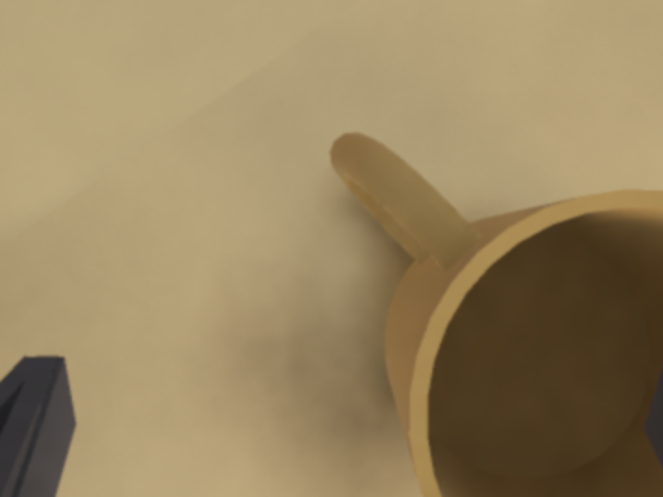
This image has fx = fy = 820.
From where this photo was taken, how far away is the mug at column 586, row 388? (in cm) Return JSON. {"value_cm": 25.3}
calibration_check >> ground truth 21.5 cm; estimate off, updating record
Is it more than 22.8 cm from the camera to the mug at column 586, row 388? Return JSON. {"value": false}
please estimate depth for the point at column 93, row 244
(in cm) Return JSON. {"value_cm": 22.1}
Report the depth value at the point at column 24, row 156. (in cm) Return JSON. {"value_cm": 22.4}
